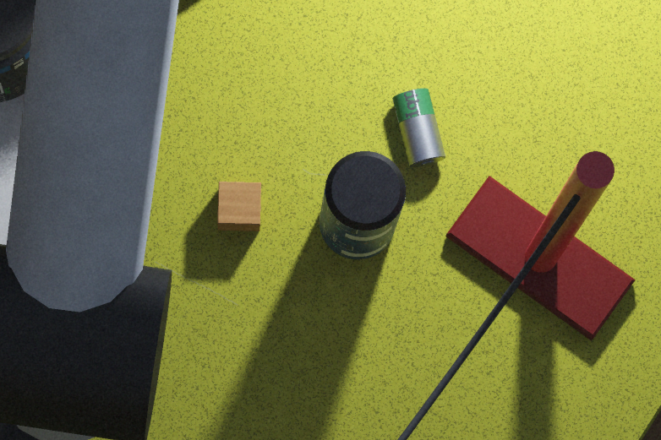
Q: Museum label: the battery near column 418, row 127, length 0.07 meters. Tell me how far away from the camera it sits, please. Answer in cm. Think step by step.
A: True size ≈ 7.0 cm (from the question)
Endpoints: (409, 90), (428, 164)
Apparent size = √((428 − 409)² + (164 − 90)²) = 76 px
Focal length ≈ 3350 px
Distance = focal length × true size ÷ apparent size = 3350 × 7.0 ÷ 76 = 308.6 cm
